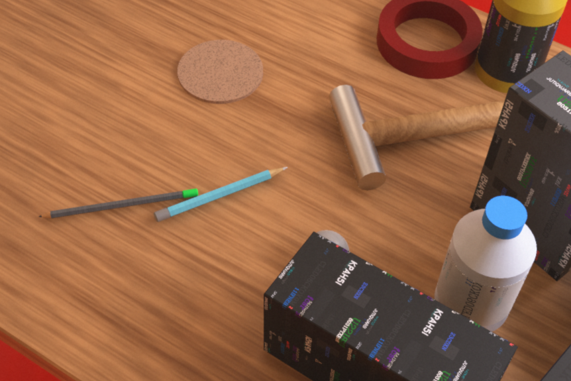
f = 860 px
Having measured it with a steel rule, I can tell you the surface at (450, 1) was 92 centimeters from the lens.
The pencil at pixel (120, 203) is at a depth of 77.4 centimeters.
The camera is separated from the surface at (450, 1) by 92 centimeters.
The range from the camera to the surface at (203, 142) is 82.8 centimeters.
